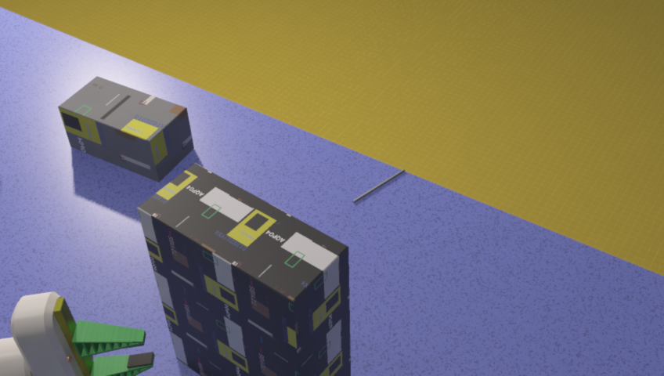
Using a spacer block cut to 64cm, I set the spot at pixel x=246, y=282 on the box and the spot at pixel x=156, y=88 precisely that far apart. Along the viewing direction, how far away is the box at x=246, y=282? About 69.1cm
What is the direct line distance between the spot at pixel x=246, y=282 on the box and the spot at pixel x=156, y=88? 64cm
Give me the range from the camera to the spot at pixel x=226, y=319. About 75.9cm
